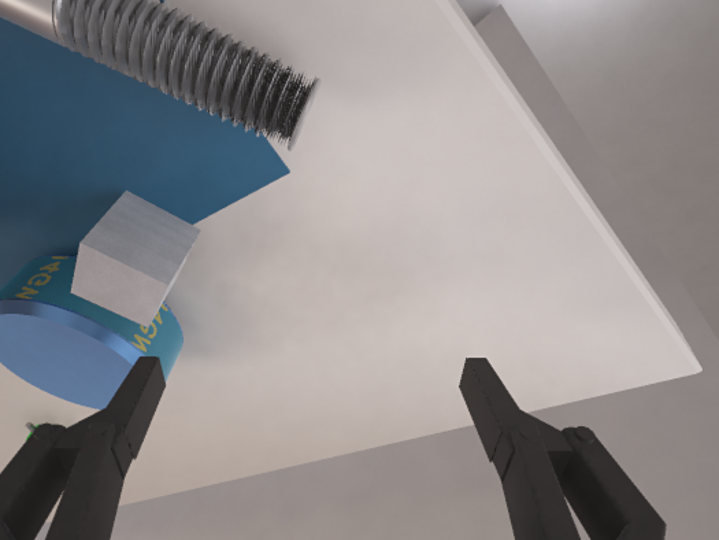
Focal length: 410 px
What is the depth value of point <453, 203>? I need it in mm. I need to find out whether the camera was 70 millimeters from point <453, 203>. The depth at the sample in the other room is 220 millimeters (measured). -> 140 millimeters
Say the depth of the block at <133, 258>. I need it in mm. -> 131 millimeters
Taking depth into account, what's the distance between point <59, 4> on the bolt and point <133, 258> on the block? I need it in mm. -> 74 millimeters
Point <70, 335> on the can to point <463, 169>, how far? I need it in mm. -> 160 millimeters
